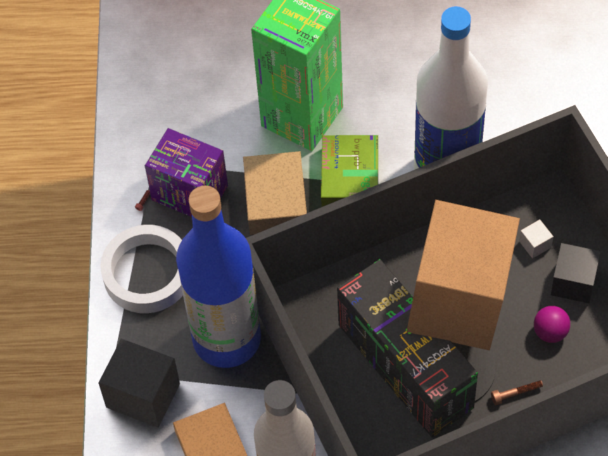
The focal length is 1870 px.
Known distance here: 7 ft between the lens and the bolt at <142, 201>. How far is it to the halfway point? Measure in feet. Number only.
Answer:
3.5
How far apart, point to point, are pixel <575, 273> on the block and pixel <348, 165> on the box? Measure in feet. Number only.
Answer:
0.9
